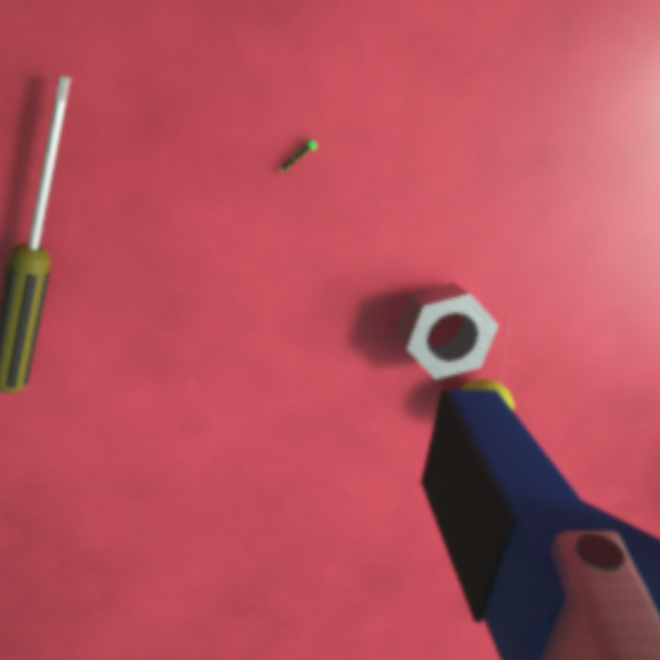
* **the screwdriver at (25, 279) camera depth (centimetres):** 29
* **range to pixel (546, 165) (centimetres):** 34
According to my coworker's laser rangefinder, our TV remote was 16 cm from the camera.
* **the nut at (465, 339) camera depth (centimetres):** 35
